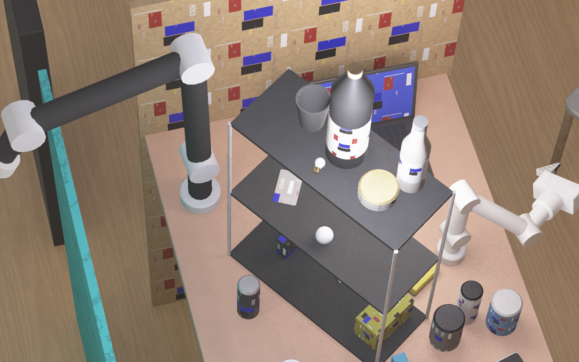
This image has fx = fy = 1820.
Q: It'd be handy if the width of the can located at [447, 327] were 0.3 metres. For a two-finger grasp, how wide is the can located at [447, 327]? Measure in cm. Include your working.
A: Depth ≈ 417.1 cm
Opposite edges: (431, 324), (461, 331)
Size in pixels = sqrt((461 - 431)^2 + (331 - 324)^2) = 31 px
Physical size = depth * size in pixels / focal length = 417.1 * 31 / 1820 = 7.1 cm
